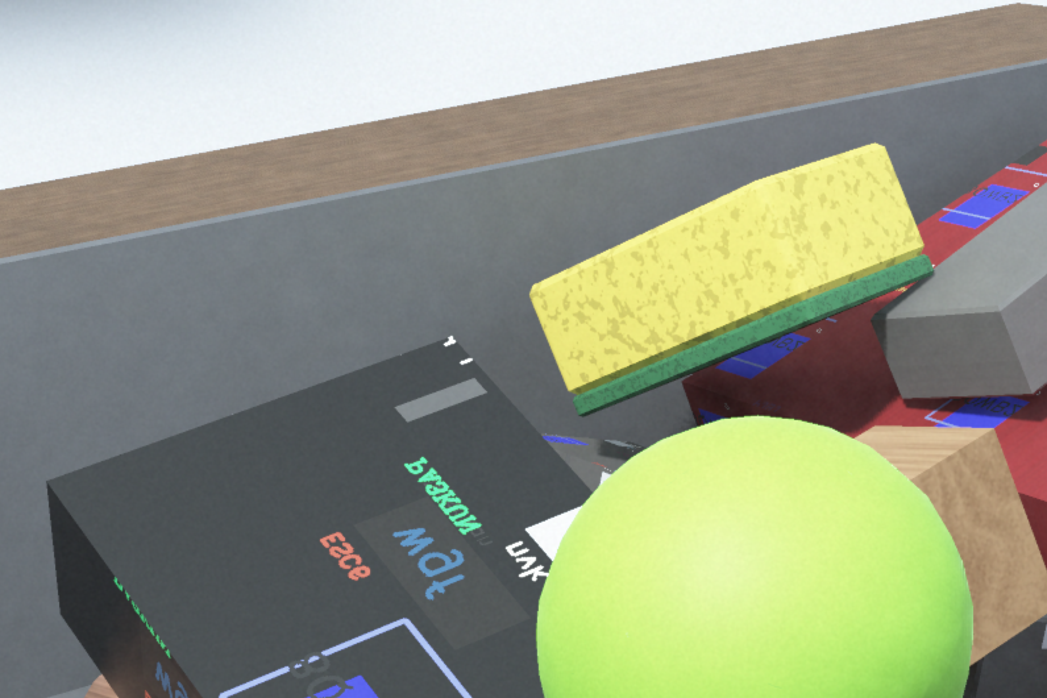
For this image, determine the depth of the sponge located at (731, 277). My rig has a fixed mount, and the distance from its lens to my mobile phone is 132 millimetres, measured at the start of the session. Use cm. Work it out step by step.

Physical span ≈ 10.3 cm
Edge pixels: (551, 348), (906, 202)
Span in the image = √((906 − 551)² + (348 − 202)²) = 384 px
Focal length ≈ 2650 px
Depth = focal length × physical span / span in the image = 2650 × 10.3 / 384 = 71.1 cm
